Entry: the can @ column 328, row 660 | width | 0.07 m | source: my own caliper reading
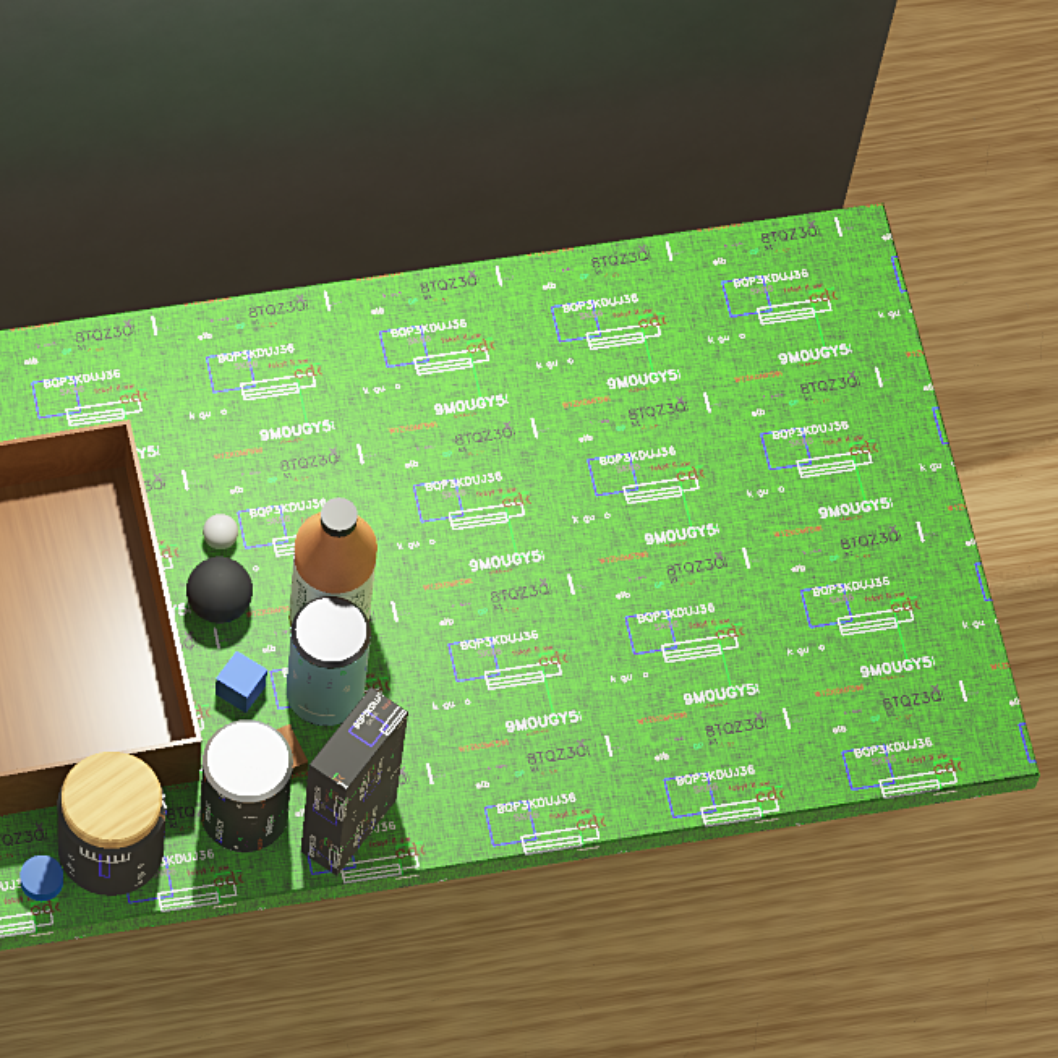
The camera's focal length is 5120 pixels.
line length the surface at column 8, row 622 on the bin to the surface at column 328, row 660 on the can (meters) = 0.33
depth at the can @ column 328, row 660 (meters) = 4.5
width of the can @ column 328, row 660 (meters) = 0.07
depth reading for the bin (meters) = 4.65
